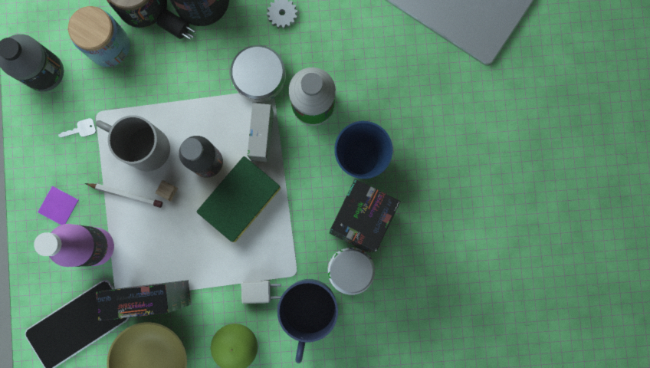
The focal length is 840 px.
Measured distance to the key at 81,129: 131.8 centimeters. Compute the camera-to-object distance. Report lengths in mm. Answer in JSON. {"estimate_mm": 1318}
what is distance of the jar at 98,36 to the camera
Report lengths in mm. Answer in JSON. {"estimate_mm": 1223}
